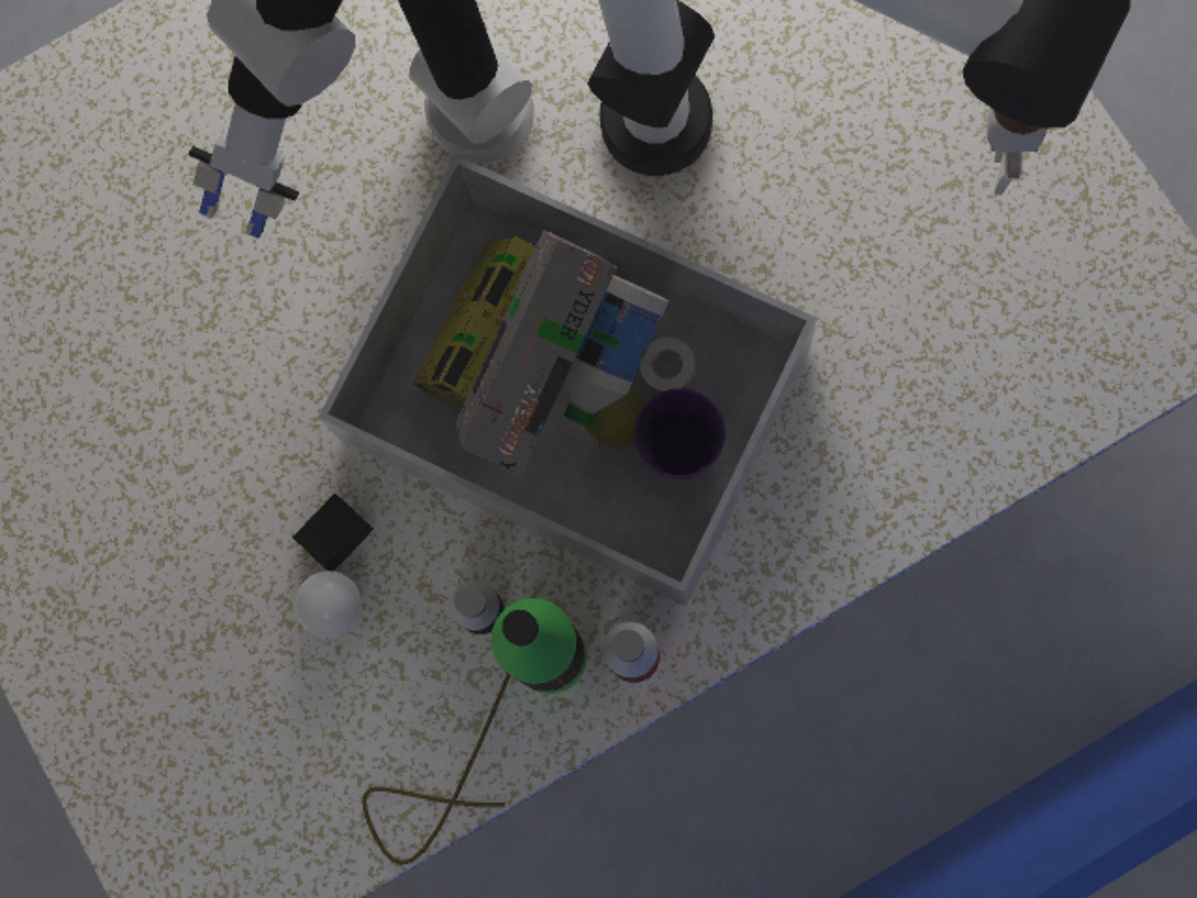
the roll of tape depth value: 1.9 meters
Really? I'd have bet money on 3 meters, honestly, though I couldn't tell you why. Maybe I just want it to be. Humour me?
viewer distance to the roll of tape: 1.9 meters
